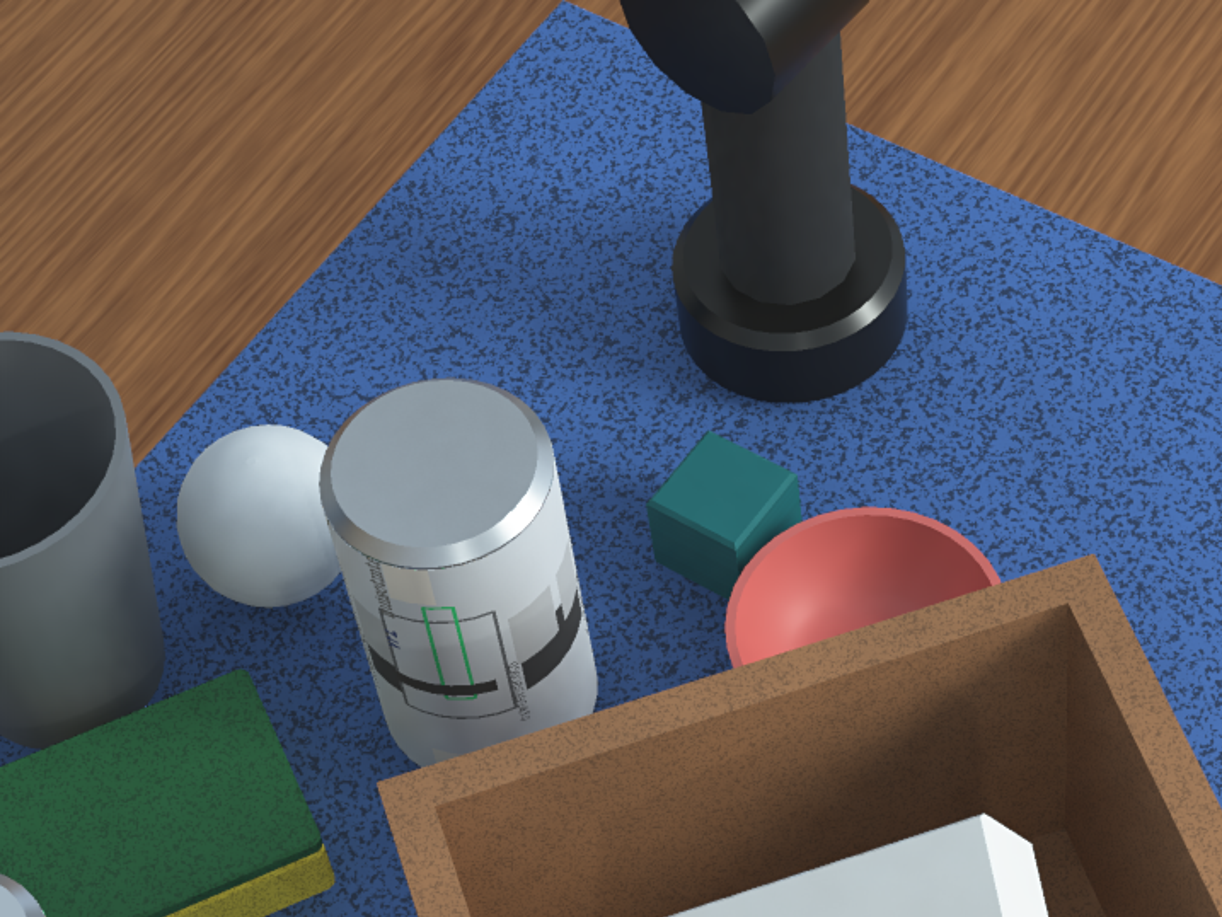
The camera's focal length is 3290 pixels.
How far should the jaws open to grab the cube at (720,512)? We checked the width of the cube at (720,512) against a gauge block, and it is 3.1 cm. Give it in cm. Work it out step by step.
Actual size = 3.1 cm, as given
Answer: 3.1 cm
